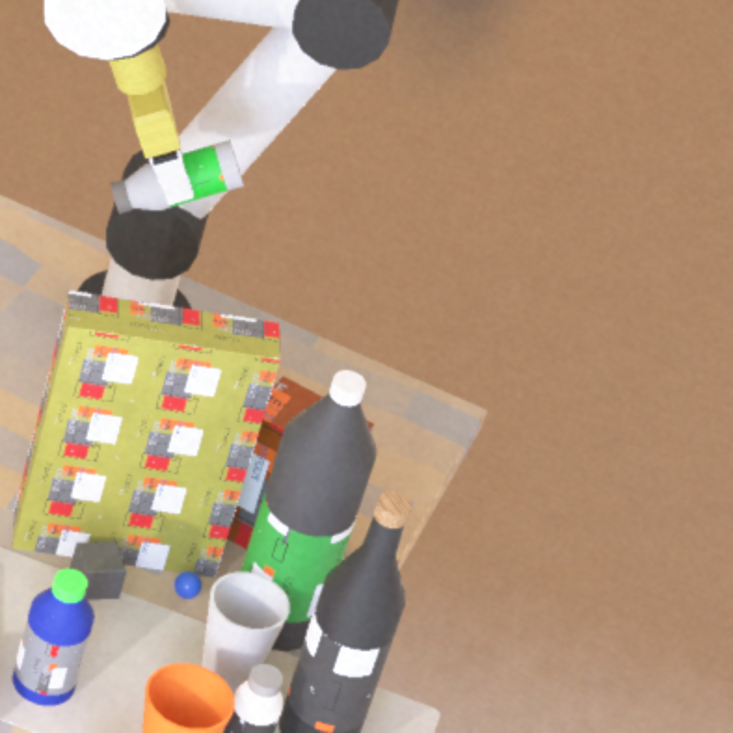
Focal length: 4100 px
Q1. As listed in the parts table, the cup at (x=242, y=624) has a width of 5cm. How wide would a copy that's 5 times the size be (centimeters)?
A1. Going by the figure you gave, it's 25cm.

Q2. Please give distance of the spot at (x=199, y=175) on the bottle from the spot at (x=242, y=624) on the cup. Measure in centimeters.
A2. From the spot at (x=199, y=175) on the bottle to the spot at (x=242, y=624) on the cup it is 32cm.

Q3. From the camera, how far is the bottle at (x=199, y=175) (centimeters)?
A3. Relative to the camera, the bottle at (x=199, y=175) sits at a depth of 286cm.

